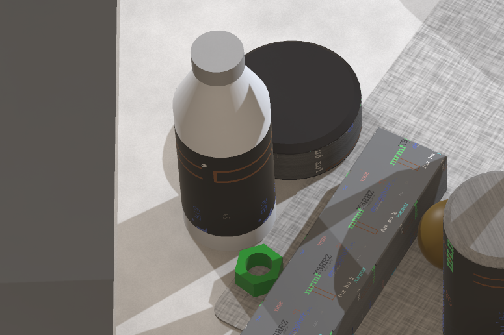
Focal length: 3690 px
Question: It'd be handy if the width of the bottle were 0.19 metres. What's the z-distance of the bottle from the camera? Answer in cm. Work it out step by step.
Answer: Real span ≈ 5.5 cm
Endpoints: (176, 144), (272, 136)
Span in pixels = √((272 − 176)² + (144 − 136)²) = 96 px
Depth = focal length × real span / span in pixels = 3690 × 5.5 / 96 = 211.4 cm
